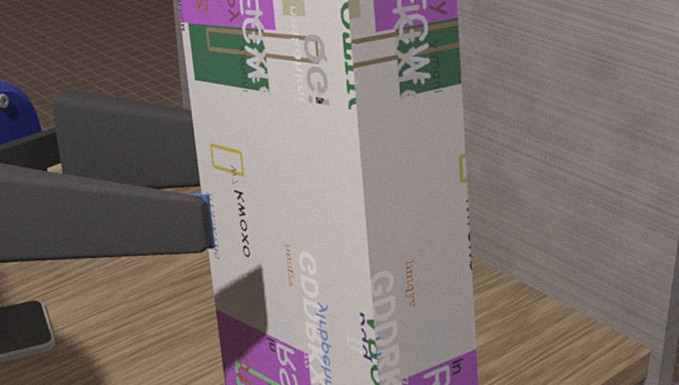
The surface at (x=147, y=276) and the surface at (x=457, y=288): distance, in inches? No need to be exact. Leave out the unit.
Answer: 27
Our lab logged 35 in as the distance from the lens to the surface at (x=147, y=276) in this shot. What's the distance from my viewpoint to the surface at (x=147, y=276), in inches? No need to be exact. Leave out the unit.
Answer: 35
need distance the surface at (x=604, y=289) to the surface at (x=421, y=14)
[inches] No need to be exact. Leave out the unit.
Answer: 23
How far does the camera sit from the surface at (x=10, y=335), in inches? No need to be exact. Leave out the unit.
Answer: 32
